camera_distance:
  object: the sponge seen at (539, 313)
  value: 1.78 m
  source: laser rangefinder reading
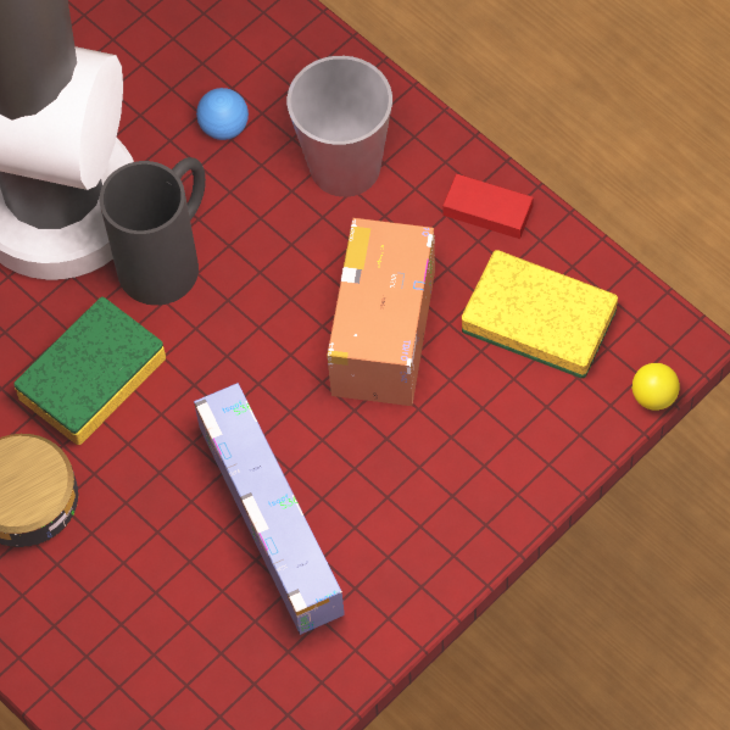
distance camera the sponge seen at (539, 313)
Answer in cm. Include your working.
Distance from the camera = 178.0 cm (as stated)
Answer: 178.0 cm
